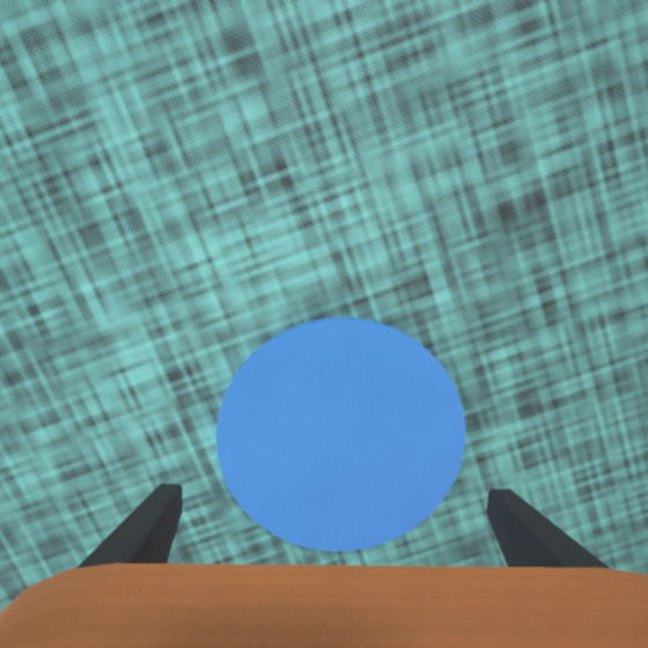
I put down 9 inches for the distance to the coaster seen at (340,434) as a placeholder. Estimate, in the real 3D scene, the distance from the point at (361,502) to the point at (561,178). Roughly 5.4 inches.
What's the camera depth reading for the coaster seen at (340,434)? Looks like 8 inches.
